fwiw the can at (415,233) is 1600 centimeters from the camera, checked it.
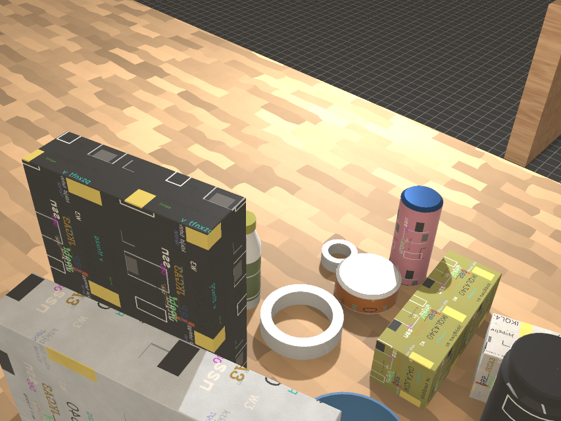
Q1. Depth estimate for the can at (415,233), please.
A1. 1600 centimeters can't be right. It looks like about 79.9 centimeters.

